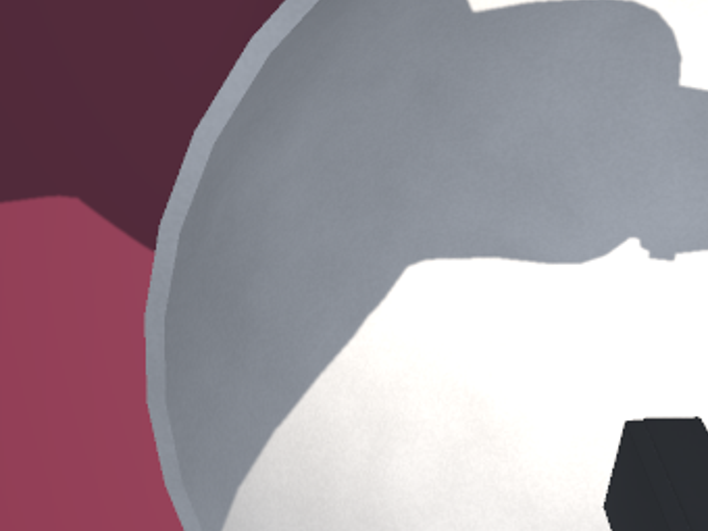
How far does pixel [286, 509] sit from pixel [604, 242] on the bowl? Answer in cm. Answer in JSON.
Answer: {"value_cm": 8.1}
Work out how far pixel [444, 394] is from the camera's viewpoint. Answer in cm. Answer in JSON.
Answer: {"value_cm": 19.2}
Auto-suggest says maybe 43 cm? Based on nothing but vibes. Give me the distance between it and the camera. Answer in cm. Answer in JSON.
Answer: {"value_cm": 19.2}
